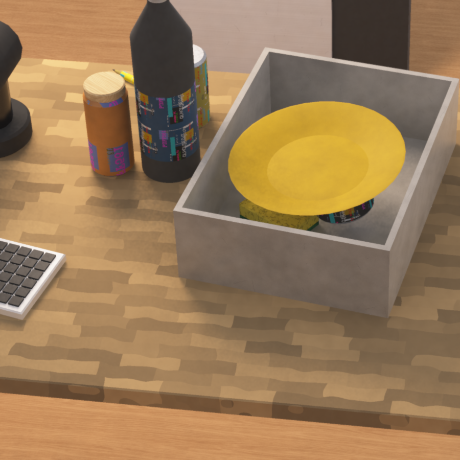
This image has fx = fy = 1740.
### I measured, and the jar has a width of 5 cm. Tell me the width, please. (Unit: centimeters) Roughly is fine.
5 cm

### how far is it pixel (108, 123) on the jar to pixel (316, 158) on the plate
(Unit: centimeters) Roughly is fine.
approx. 24 cm

